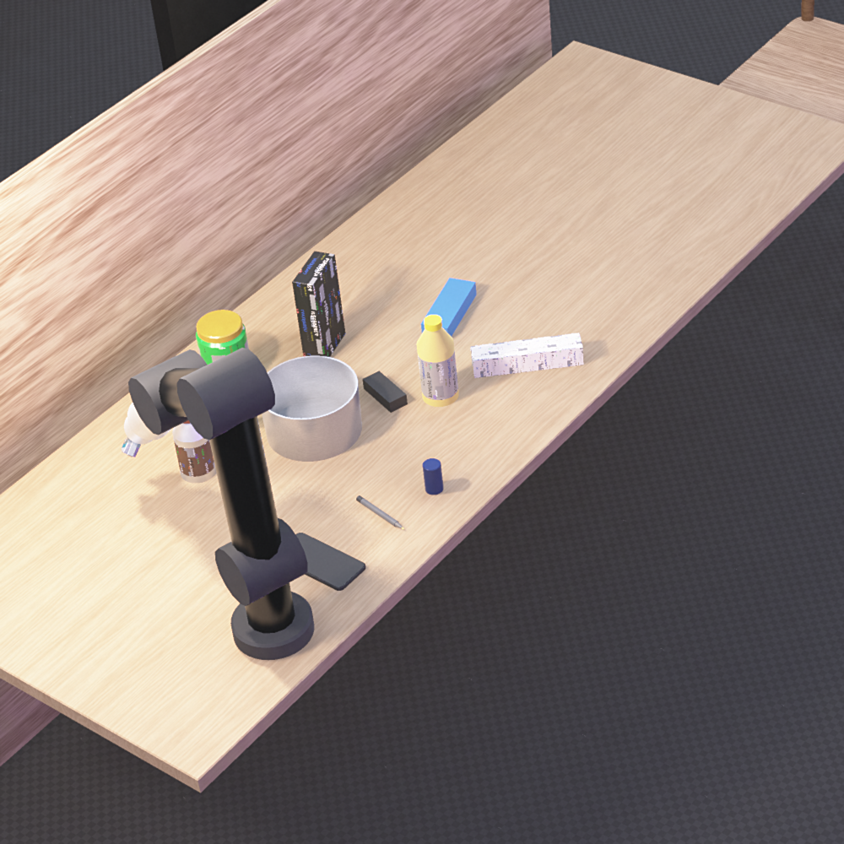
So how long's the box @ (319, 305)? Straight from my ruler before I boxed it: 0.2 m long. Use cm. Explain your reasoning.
Actual span = 20.0 cm (as stated)
Answer: 20.0 cm
